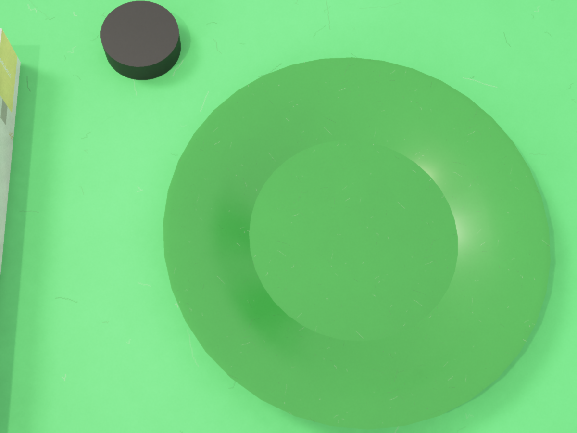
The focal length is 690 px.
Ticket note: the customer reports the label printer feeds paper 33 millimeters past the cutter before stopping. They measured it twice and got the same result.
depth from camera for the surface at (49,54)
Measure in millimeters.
336 millimeters

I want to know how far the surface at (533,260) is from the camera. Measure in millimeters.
300 millimeters

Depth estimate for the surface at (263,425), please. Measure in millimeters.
285 millimeters

